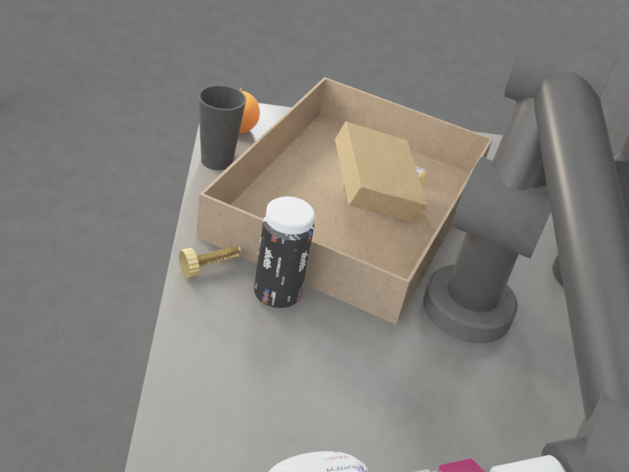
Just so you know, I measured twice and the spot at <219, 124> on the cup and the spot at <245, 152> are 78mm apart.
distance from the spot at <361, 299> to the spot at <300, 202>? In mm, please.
200
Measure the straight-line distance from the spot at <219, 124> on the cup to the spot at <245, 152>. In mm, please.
78
